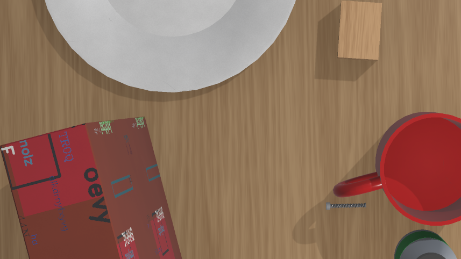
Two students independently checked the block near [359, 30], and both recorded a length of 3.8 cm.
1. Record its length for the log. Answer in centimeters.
3.8 cm.
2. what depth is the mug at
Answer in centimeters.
101.1 cm.
